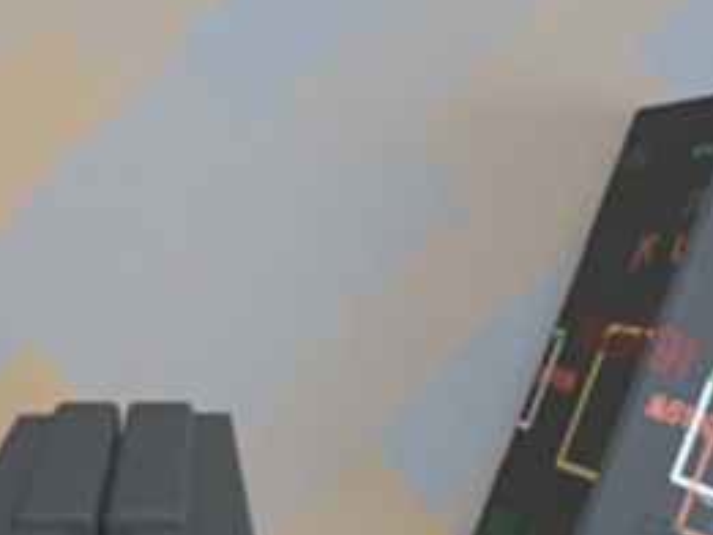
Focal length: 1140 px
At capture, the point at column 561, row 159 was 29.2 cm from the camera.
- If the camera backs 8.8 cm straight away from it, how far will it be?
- 38 cm
